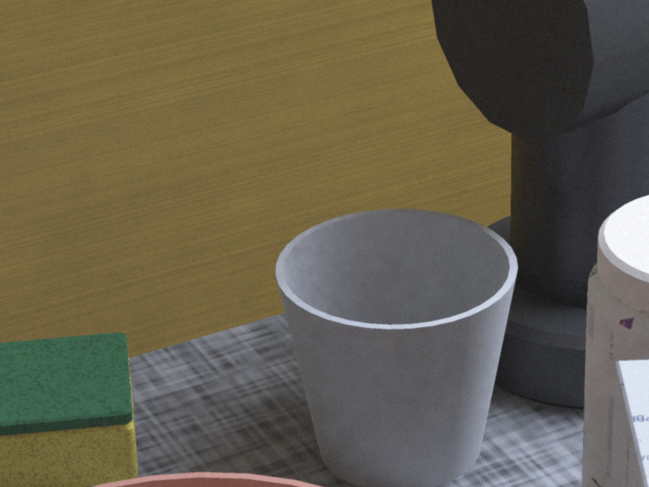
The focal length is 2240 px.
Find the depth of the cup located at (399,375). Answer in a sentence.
The z-distance from the camera to the cup located at (399,375) is 82.5 cm.
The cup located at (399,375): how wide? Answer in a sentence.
Measured across, the cup located at (399,375) comes to 8.1 cm.
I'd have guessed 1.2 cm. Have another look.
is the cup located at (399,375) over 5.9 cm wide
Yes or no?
yes
